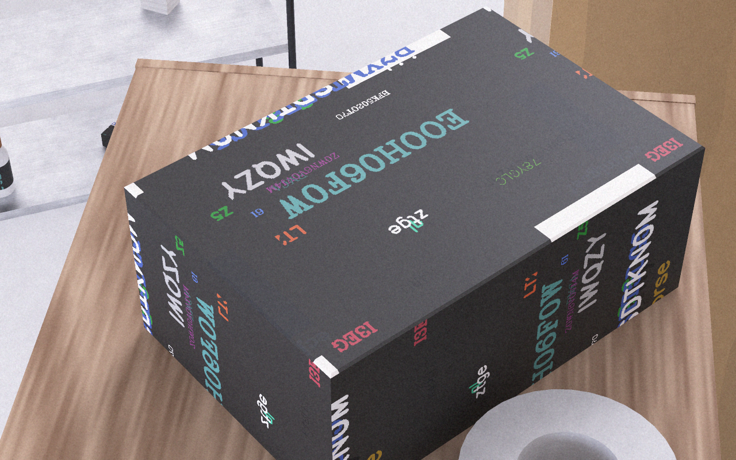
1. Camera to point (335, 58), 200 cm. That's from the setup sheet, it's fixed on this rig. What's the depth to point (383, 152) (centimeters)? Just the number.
37.9
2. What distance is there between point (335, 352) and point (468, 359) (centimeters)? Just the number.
4.3
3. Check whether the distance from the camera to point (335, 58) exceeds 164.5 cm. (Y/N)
Y.
